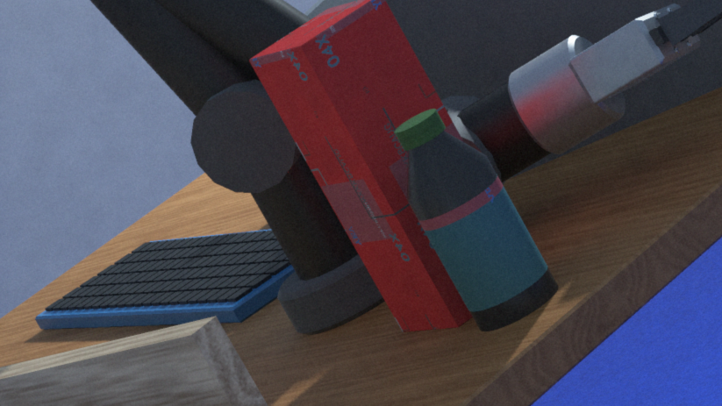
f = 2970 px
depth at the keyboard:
2.42 m
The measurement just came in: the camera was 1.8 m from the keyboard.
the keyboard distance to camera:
1.8 m
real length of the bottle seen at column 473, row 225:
0.11 m
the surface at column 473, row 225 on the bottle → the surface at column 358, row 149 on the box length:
0.07 m
